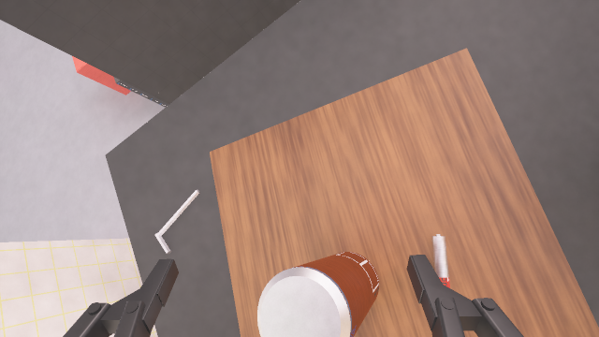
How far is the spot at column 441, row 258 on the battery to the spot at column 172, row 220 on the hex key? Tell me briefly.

Just about 290 mm.

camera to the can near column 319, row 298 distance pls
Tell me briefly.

About 158 mm from the camera.

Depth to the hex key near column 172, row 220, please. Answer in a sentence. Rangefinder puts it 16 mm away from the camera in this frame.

Roughly 363 mm. The 16 mm figure must have the wrong number or unit.

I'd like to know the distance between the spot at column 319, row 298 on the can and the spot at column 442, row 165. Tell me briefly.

Just about 178 mm.

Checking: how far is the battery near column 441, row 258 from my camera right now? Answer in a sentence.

I'd say 250 mm.

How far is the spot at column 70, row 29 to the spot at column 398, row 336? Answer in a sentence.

The distance is about 606 mm.

